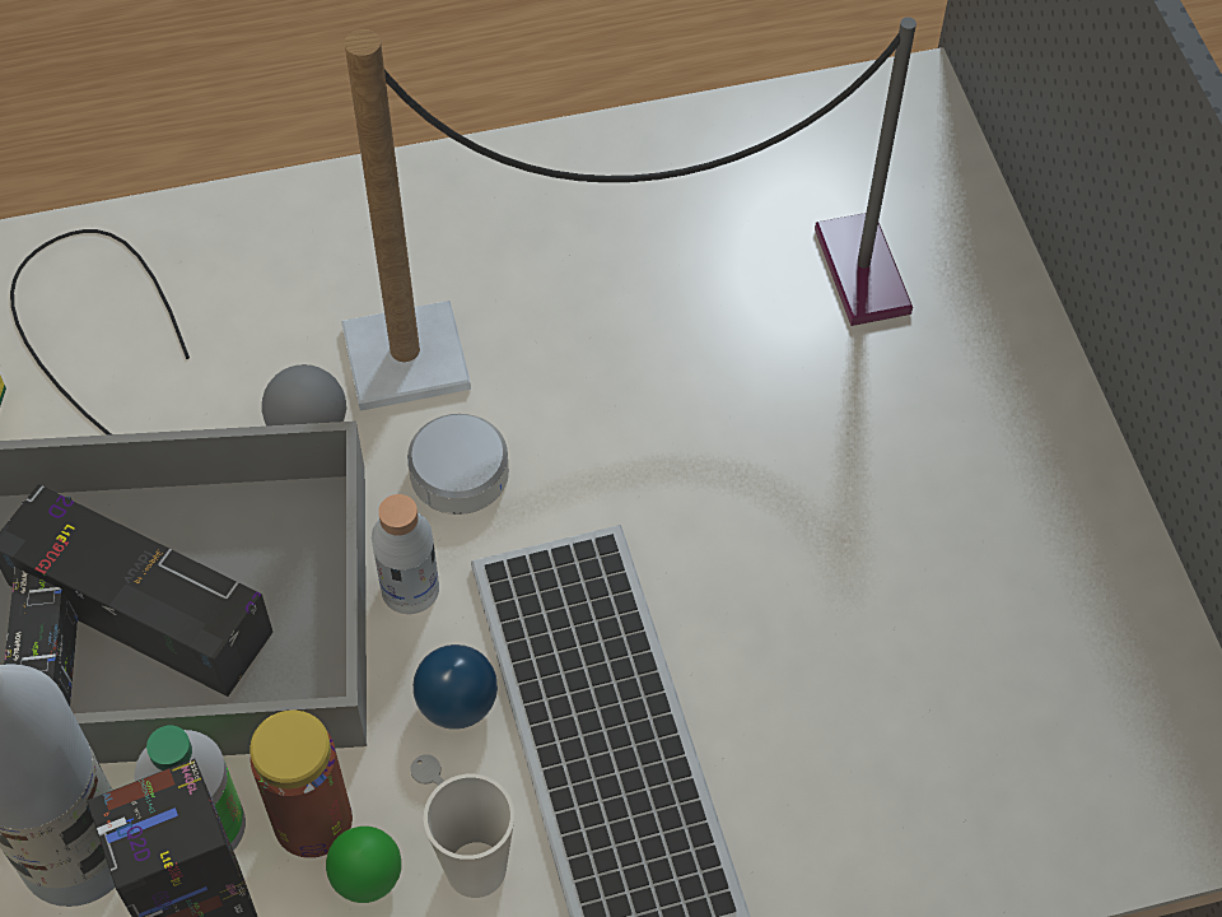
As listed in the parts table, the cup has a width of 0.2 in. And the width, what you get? Roughly 0.2 ft. The 0.2 in figure must have the wrong number or unit.
